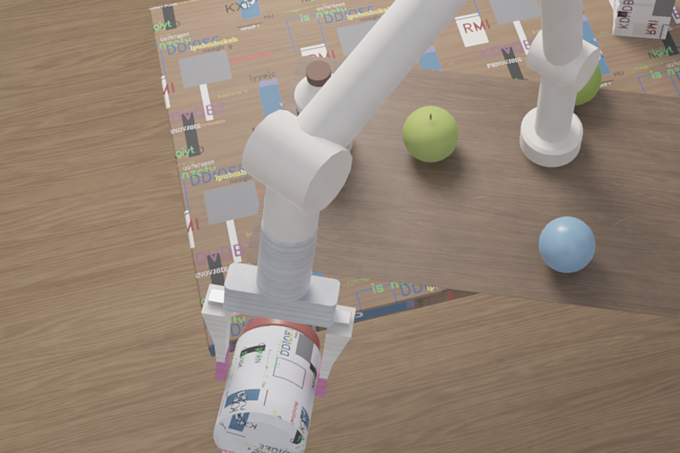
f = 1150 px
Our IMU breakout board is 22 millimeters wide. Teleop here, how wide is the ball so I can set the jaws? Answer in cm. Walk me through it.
Depth: about 134.3 cm
Edge pixels: (544, 227), (589, 261)
Apparent size = sqrt((589 - 544)^2 + (261 - 227)^2) = 56 px
Actual size = depth * apparent size / focal length = 134.3 * 56 / 1150 = 6.5 cm
